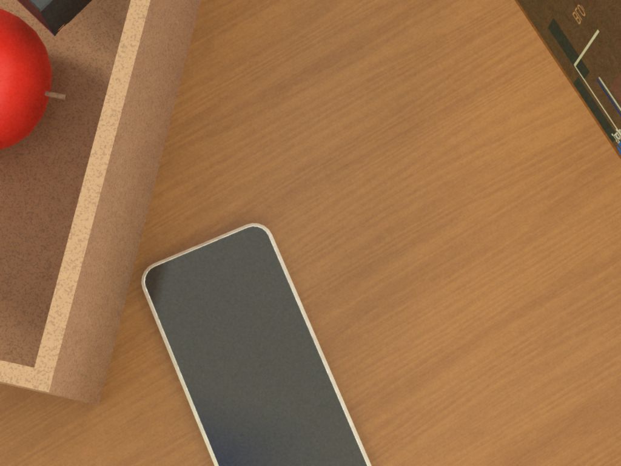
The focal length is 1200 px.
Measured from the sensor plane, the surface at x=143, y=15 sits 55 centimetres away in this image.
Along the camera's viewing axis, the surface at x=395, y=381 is 64.8 centimetres out.
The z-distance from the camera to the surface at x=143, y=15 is 55 centimetres.
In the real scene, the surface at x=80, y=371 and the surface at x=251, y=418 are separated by 10.4 centimetres, point to point.
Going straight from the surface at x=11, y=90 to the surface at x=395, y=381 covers 25.2 centimetres.
